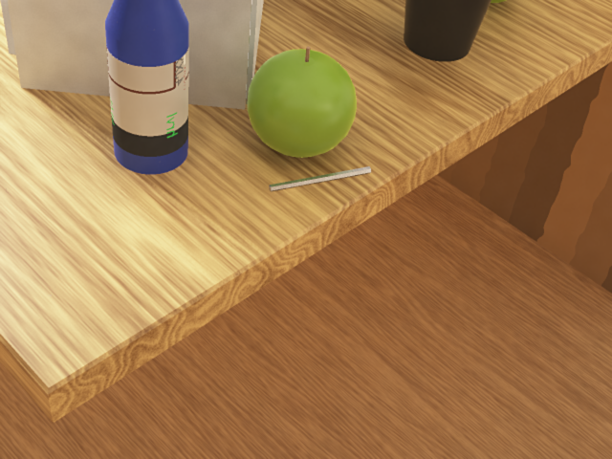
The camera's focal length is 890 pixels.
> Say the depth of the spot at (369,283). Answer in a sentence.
The range from the camera to the spot at (369,283) is 1.663 meters.
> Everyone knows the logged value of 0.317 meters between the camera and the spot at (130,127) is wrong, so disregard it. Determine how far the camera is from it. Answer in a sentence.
The depth of the spot at (130,127) is 0.551 meters.
